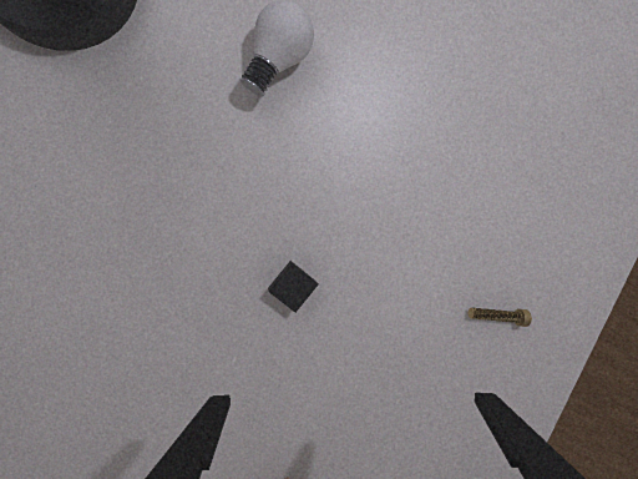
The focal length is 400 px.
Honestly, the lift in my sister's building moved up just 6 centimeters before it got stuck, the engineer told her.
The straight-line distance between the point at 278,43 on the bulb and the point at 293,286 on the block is 14 centimeters.
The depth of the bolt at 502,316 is 28 centimeters.
